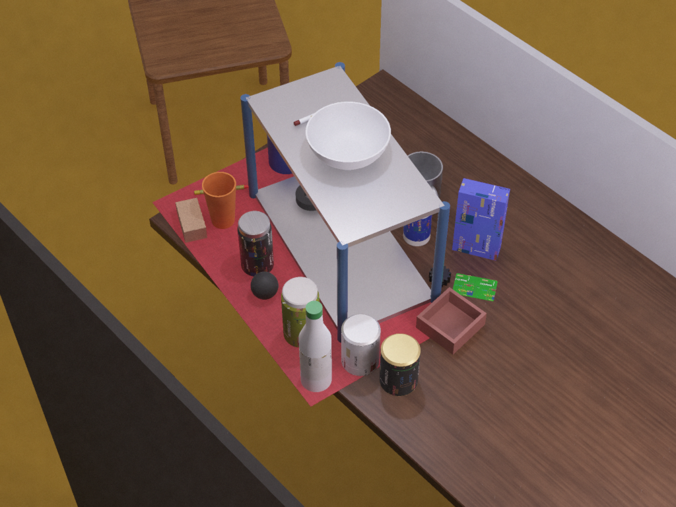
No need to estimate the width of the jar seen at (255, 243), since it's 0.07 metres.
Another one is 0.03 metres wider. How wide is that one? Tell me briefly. It works out to 0.1 metres.
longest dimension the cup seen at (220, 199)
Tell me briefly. 0.13 metres end to end.
